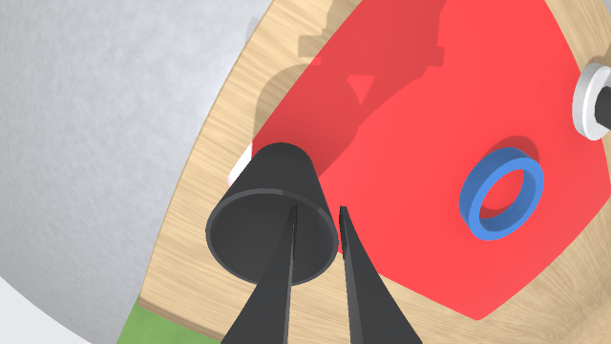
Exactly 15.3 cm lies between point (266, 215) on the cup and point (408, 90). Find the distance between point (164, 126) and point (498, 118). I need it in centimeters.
126.6 cm
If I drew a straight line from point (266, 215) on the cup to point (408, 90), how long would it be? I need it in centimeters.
15.3 cm
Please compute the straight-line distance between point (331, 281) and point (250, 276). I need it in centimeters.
15.8 cm
